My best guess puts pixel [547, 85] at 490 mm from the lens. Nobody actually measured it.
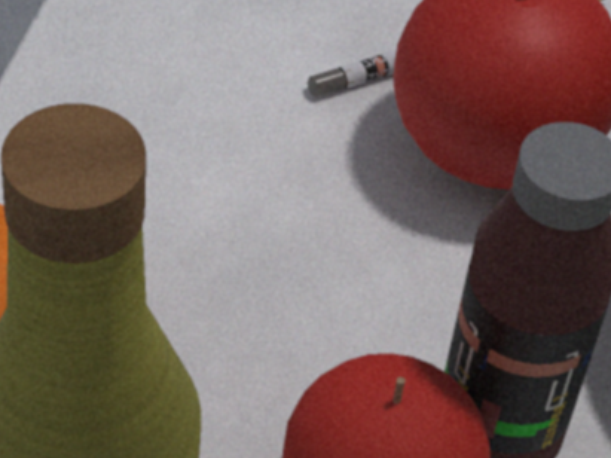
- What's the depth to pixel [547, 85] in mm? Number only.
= 653
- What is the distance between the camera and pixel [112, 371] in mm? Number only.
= 421
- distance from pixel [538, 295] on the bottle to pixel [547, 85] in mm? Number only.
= 122
